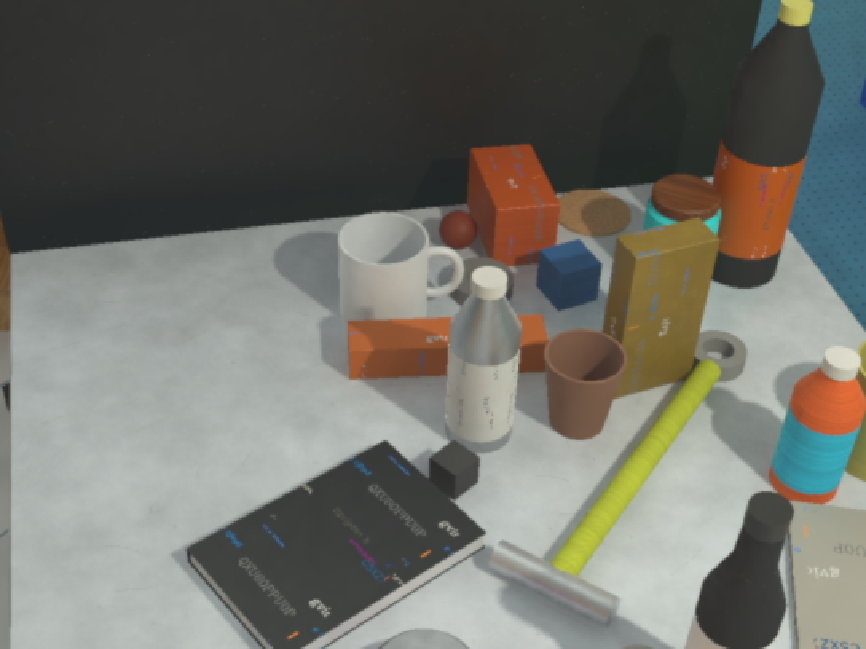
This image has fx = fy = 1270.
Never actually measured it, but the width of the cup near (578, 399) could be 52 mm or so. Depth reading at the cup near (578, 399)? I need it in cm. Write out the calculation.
True size ≈ 6.3 cm
Opposite edges: (547, 384), (618, 384)
Size in the image = 618 - 547 = 71 px
Distance = focal length · true size / size in the image = 1270 · 6.3 / 71 = 112.7 cm
